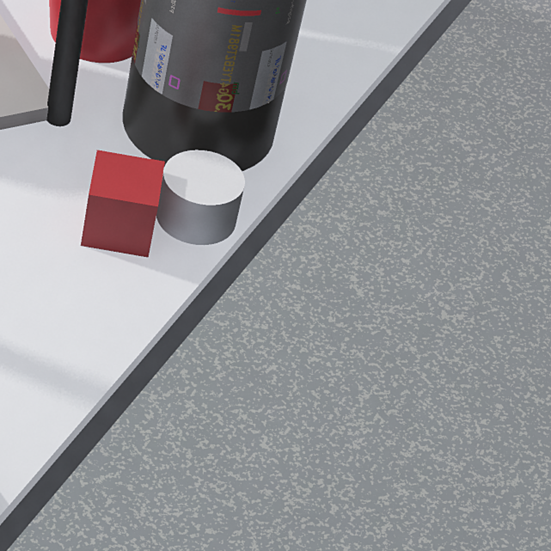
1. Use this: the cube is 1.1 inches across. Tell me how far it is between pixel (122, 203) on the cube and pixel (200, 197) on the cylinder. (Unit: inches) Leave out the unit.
1.4
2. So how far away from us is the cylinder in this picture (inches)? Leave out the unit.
34.5
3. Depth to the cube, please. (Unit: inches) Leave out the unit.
33.8
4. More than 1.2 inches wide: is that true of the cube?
Nope.
